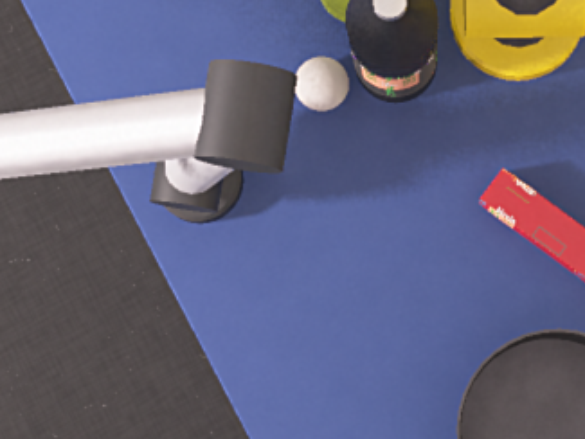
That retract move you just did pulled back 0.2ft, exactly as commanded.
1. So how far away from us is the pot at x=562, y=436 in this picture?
It's roughly 6.5ft from the lens.
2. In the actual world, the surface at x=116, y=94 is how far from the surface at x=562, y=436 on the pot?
Approximately 1.9ft.
